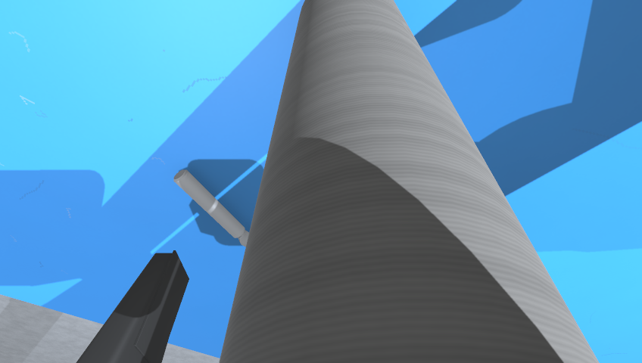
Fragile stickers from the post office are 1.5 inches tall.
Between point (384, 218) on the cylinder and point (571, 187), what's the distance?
Measured in 3D, the distance from point (384, 218) on the cylinder to point (571, 187) is 5.2 inches.
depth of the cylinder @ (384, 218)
In camera coordinates, the cylinder @ (384, 218) has a depth of 0.8 inches.
